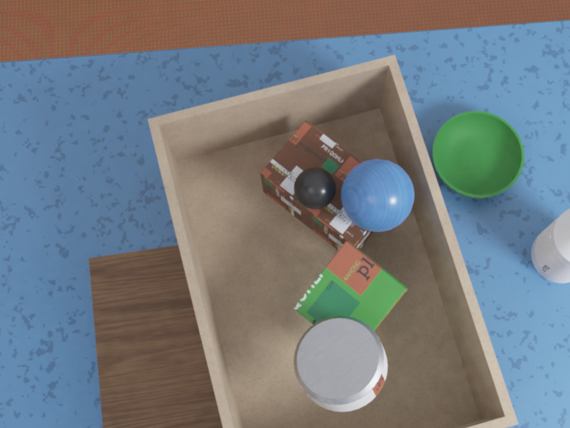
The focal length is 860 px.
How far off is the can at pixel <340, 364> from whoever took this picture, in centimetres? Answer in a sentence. That's 79 cm.
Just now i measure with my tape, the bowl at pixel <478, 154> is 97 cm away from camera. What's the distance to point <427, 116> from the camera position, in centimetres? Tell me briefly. 98.8 cm.
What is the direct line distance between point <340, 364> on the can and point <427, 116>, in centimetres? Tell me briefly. Straight line: 33.9 cm.
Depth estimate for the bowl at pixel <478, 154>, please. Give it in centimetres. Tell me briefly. 97 cm, going by the figure you gave.
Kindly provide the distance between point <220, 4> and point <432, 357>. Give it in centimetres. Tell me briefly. Straight line: 117.8 cm.
